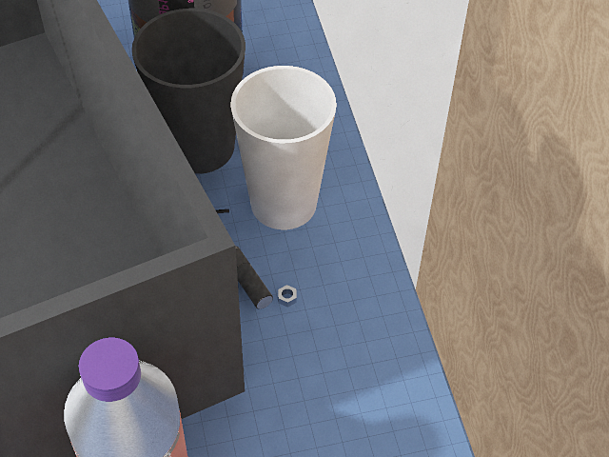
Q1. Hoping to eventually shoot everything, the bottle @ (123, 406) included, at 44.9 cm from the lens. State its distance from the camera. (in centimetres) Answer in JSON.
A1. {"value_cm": 53.7}

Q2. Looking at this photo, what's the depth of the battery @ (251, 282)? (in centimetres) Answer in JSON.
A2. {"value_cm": 74}

